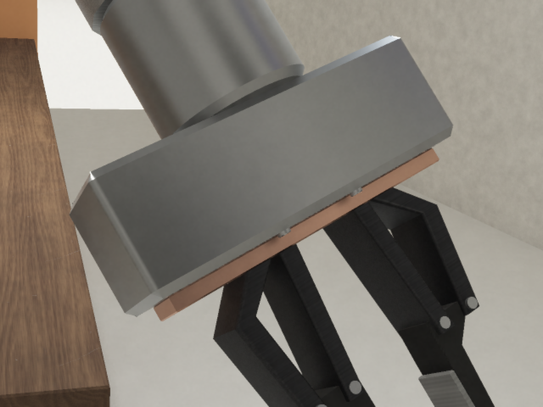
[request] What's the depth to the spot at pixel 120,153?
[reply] About 182.3 inches
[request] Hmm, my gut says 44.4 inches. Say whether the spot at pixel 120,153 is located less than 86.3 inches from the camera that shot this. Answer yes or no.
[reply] No
